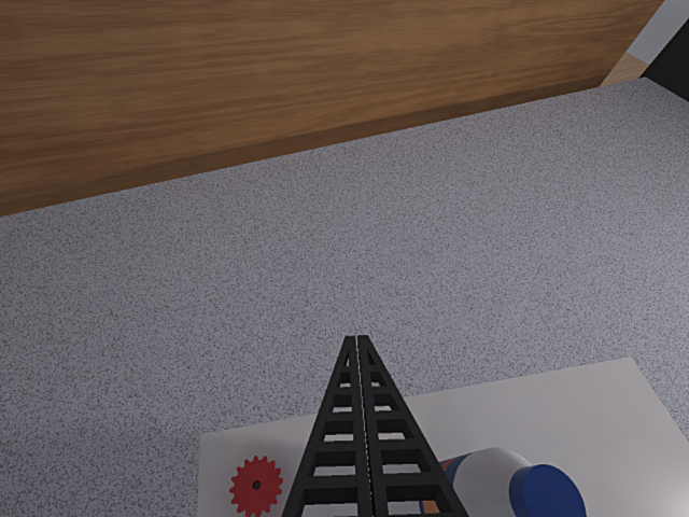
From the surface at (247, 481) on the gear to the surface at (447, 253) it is 30.7 centimetres.
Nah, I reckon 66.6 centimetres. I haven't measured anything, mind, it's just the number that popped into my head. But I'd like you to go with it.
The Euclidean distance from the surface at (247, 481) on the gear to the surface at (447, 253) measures 30.7 centimetres.
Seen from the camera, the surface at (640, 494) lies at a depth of 28.9 centimetres.
